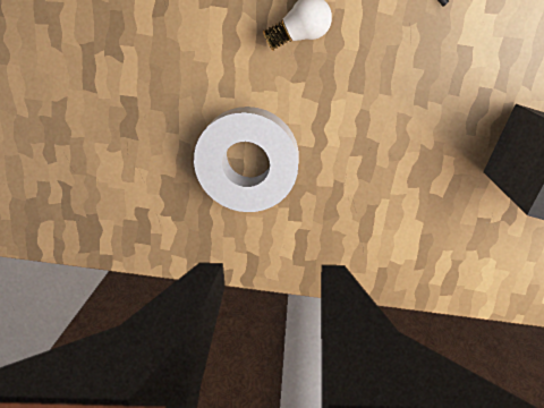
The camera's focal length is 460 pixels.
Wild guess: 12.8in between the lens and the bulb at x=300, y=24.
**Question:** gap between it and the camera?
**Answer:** 10.4in

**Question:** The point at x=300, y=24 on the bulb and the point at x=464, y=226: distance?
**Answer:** 7.4in

